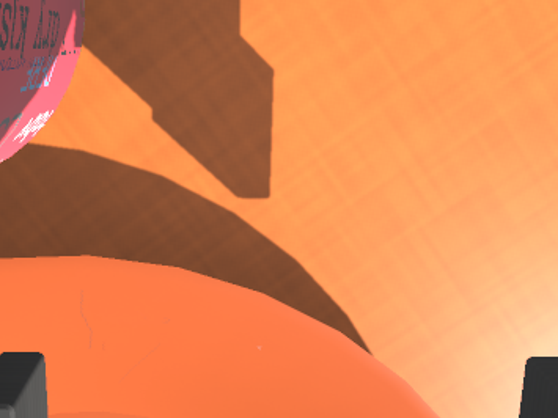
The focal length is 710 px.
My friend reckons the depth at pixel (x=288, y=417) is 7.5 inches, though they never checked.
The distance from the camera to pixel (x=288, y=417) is 6 inches.
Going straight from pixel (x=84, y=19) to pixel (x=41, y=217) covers 1.7 inches.
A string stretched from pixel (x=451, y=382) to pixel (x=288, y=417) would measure 1.6 inches.
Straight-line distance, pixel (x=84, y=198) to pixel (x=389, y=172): 2.6 inches.
